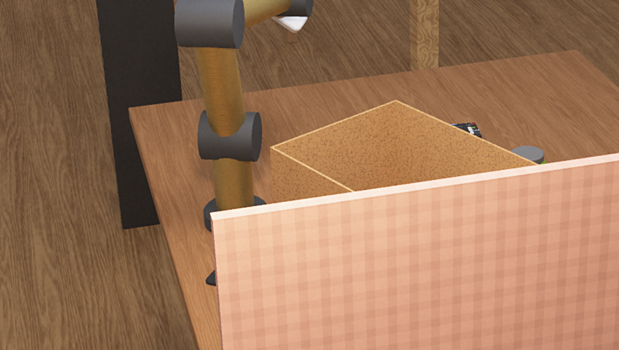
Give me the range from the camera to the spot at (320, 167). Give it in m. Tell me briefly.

Maybe 2.55 meters.

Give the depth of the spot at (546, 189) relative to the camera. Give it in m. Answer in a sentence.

It's about 1.86 meters away.

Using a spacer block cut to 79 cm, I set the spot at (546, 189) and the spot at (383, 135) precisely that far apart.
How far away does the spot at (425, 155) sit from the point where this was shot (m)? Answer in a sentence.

It's 2.59 meters away.

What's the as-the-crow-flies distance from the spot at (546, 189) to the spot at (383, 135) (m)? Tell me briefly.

From what you told me, 0.79 meters.

